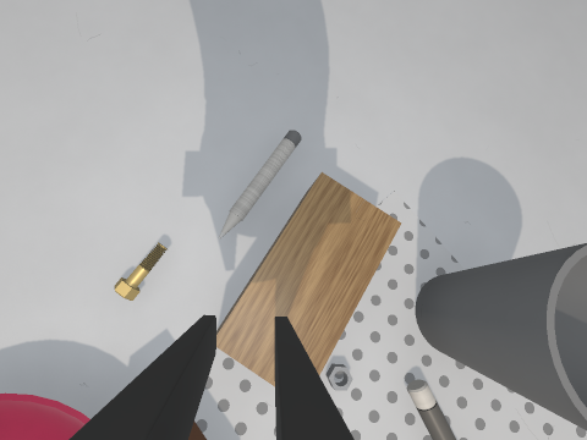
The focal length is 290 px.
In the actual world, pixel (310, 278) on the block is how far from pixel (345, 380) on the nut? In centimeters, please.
Approximately 7.5 cm

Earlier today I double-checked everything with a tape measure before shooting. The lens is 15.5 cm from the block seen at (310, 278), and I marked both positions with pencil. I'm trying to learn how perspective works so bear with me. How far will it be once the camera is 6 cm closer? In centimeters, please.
9.5 cm

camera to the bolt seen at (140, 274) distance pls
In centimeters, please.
Approximately 16.5 cm

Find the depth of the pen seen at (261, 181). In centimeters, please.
Approximately 19 cm

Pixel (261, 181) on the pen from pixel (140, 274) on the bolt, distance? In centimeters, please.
Approximately 9.3 cm

